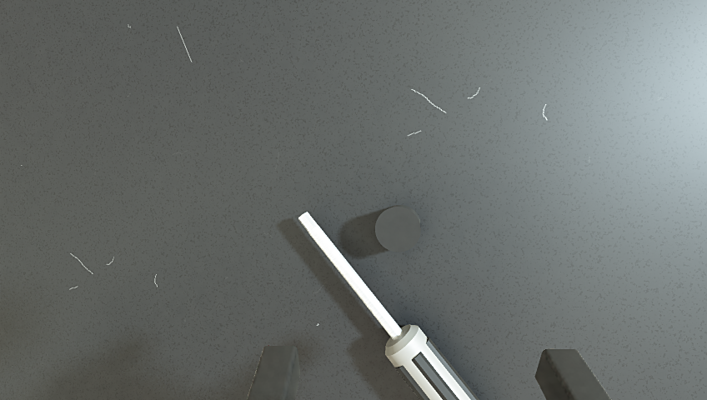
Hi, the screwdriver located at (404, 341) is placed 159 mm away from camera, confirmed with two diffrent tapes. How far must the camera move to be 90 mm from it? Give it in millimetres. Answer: 69 mm.
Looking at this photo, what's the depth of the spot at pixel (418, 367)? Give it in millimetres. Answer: 156 mm.
